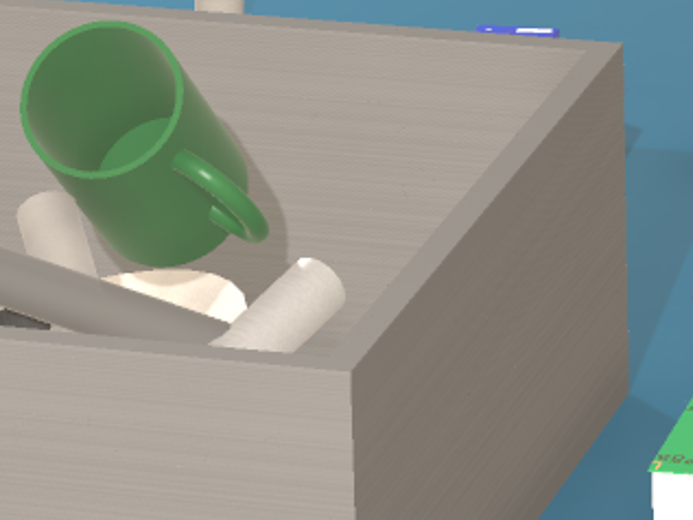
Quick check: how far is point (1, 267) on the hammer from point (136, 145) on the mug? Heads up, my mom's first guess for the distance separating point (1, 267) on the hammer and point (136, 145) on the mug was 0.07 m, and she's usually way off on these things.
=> 0.15 m.
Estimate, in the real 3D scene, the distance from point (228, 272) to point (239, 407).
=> 0.42 m.
